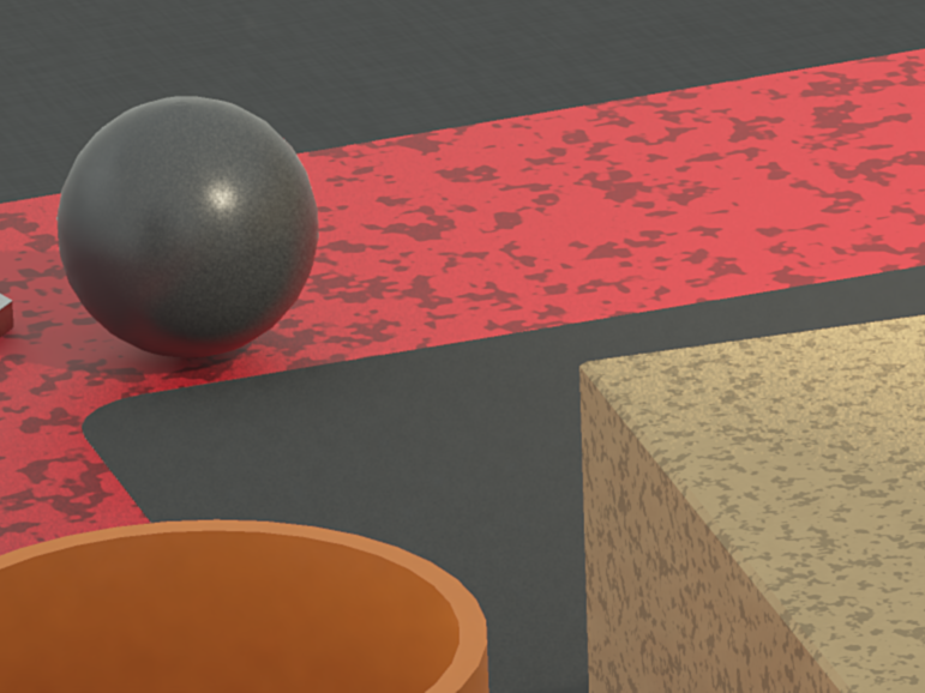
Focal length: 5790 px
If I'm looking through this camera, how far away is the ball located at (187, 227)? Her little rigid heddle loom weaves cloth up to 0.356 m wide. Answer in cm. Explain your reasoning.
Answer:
True span ≈ 4.2 cm
Opposite edges: (72, 169), (304, 285)
Span in the image = √((304 - 72)² + (285 - 169)²) = 259 px
Depth = focal length · true span / span in the image = 5790 · 4.2 / 259 = 93.9 cm
